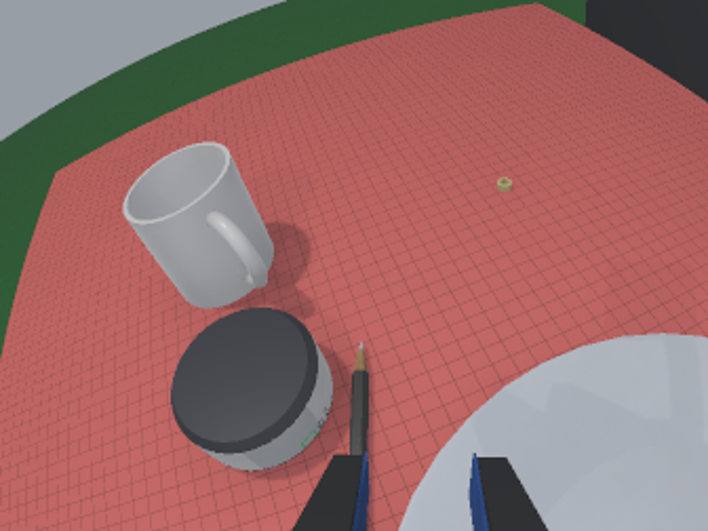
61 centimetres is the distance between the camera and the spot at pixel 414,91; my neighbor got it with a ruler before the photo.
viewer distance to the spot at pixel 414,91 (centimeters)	61
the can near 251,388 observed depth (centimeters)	30.5
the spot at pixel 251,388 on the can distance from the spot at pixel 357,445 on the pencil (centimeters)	7.9
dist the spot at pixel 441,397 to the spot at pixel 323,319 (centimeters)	12
